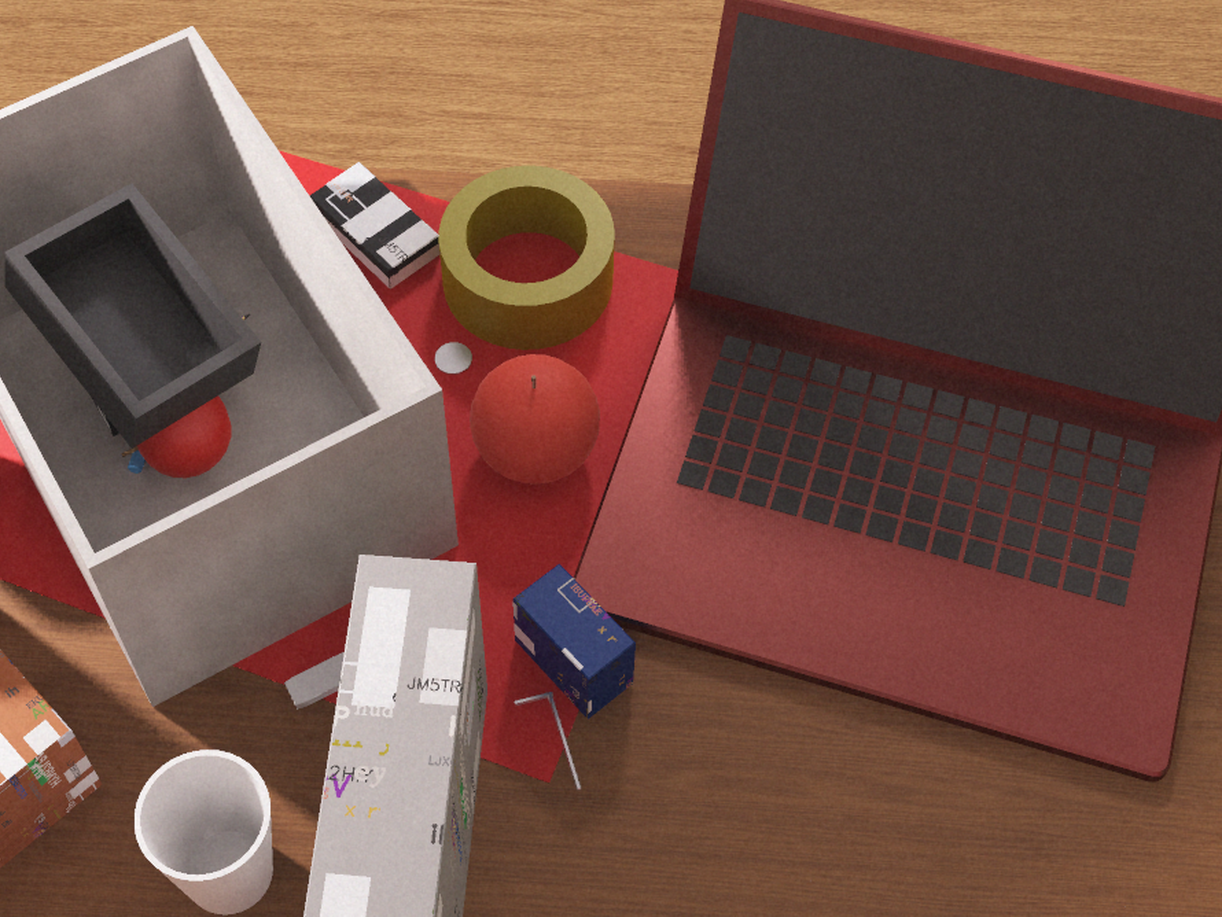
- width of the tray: 5.2 inches.
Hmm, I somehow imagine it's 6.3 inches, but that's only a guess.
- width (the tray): 5.2 inches.
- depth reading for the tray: 44.3 inches.
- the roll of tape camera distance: 48.5 inches.
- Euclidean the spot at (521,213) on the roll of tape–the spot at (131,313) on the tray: 10.4 inches.
